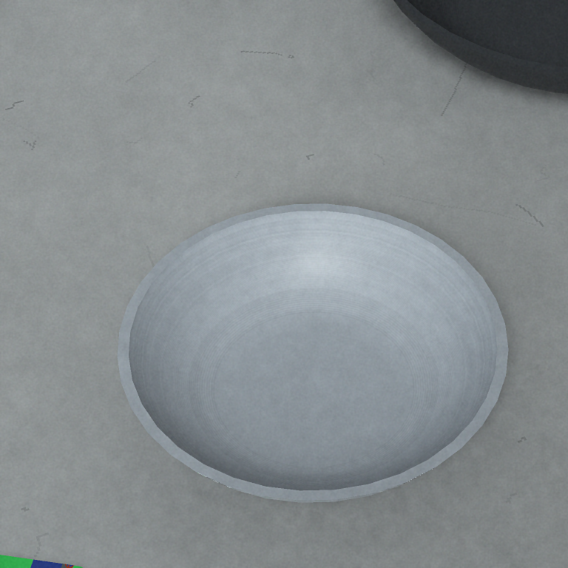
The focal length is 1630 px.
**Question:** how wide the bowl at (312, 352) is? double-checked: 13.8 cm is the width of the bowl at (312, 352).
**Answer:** 13.8 cm

